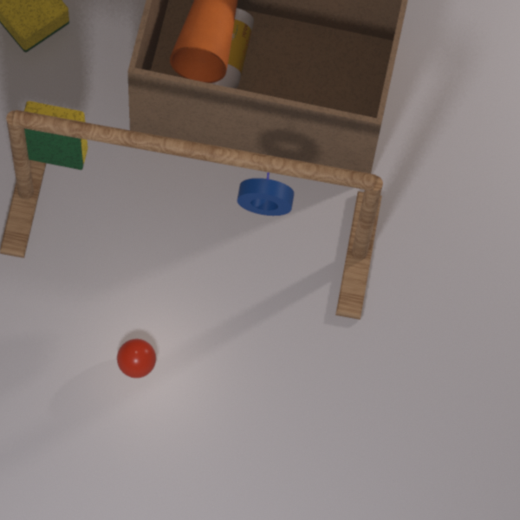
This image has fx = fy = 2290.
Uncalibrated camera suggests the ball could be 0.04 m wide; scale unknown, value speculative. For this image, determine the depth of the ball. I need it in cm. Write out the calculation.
Real size ≈ 4.4 cm
Edge pixels: (117, 358), (155, 358)
Size in the image = 155 − 117 = 38 px
Distance = focal length × real size / size in the image = 2290 × 4.4 / 38 = 265.2 cm
